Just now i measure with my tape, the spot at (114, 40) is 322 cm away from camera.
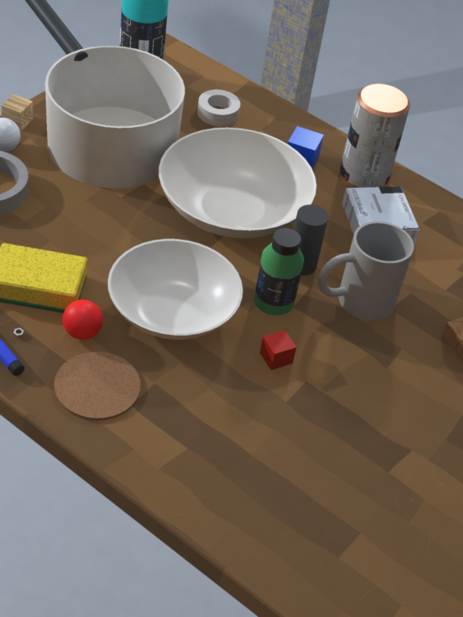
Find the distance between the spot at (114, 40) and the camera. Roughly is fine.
322 cm
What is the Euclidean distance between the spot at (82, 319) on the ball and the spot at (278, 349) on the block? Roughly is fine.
21 cm
